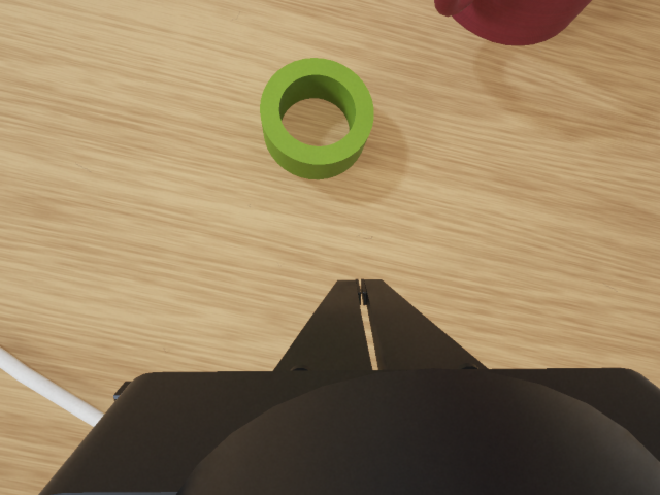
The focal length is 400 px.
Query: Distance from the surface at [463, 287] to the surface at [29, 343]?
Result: 183 millimeters
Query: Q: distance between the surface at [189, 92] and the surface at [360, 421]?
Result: 183 millimeters
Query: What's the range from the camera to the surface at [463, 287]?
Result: 179 millimeters
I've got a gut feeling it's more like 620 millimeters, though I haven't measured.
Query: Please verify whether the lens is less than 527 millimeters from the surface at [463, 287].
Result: yes
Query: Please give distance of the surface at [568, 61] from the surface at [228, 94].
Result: 171 millimeters
